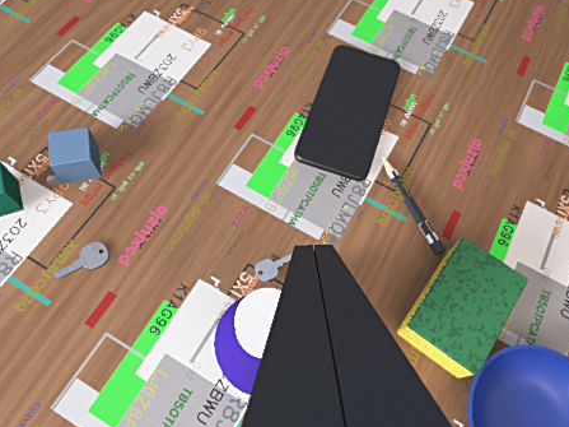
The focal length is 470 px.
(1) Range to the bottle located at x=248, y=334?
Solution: 21.1 cm
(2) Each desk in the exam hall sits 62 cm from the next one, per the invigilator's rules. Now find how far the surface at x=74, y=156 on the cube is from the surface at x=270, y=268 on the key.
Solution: 19.6 cm
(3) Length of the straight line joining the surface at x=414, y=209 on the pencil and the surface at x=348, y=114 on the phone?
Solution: 11.9 cm
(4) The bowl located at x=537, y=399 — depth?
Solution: 37.8 cm
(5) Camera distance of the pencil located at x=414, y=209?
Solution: 43.5 cm
